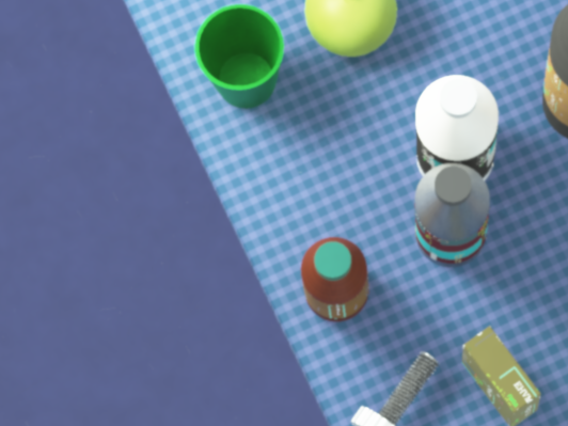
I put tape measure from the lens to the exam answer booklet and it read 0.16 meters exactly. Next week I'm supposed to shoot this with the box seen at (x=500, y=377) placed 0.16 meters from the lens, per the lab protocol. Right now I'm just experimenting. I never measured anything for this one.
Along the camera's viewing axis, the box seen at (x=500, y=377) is 2.43 meters out.
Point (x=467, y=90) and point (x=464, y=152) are 0.07 meters apart.
